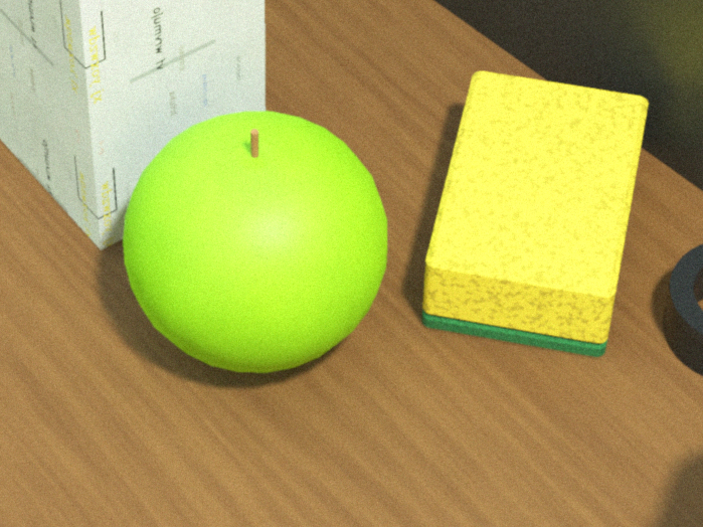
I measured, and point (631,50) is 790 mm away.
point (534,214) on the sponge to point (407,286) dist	52 mm
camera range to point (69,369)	740 mm
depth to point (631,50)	790 mm
